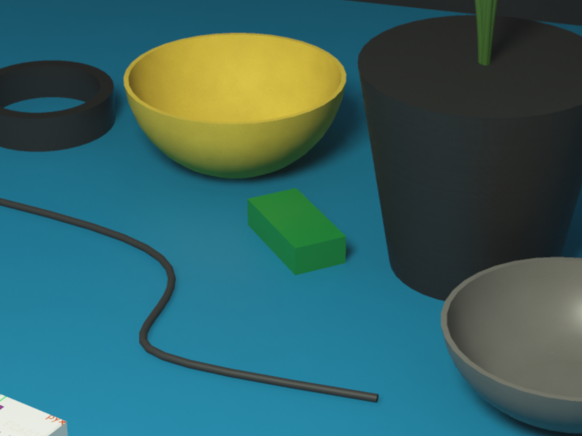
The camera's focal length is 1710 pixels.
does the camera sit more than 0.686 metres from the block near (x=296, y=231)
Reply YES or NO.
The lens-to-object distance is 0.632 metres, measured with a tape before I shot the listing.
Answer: NO
